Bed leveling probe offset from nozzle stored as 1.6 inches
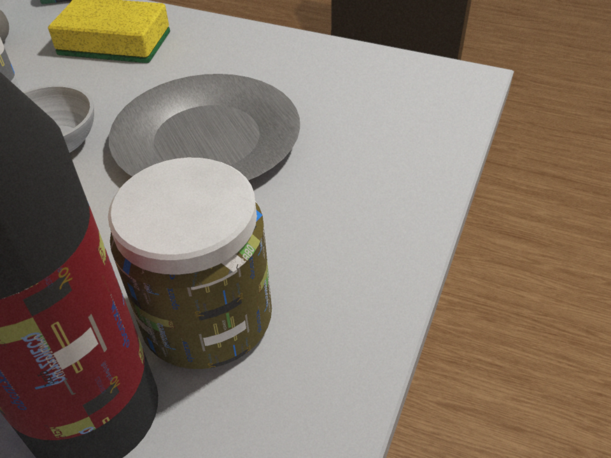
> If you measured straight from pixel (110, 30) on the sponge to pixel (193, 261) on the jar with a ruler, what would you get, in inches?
15
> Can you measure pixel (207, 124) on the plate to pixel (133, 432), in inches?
11.2
